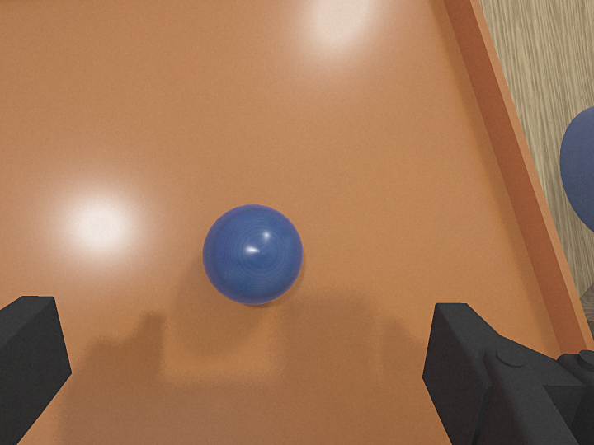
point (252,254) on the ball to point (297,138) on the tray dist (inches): 3.2
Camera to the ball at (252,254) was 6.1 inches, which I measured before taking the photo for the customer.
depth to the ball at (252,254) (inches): 6.1
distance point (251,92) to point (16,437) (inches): 7
